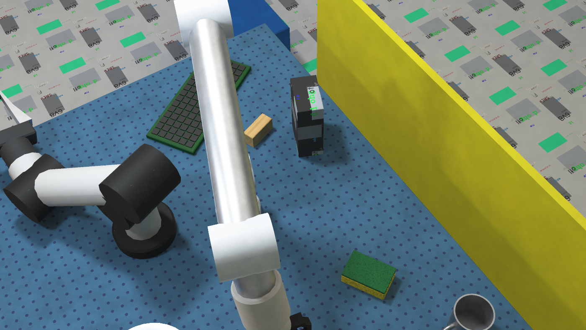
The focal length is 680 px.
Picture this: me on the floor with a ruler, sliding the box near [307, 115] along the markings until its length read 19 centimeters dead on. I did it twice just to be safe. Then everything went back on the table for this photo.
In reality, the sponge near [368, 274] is 7 centimeters wide.
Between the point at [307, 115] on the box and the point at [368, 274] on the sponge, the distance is 36 centimeters.
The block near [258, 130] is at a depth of 159 centimeters.
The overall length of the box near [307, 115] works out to 19 centimeters.
